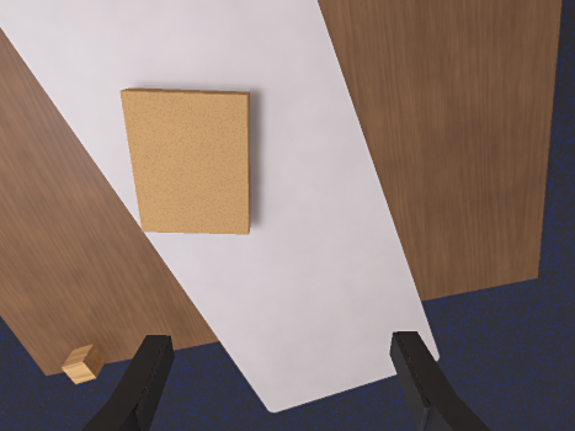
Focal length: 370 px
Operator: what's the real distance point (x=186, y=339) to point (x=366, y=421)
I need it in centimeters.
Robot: 132.1
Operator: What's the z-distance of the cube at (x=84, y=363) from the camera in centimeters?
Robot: 41.6
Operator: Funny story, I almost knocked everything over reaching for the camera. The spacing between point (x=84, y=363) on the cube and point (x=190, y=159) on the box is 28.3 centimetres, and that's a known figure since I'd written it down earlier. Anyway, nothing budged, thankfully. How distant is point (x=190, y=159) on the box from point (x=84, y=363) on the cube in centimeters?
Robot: 28.3
